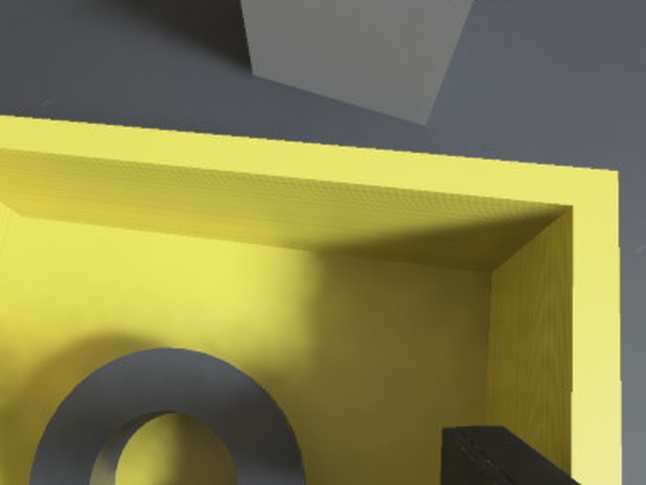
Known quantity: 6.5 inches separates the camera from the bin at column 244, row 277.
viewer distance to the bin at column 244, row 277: 6.5 inches
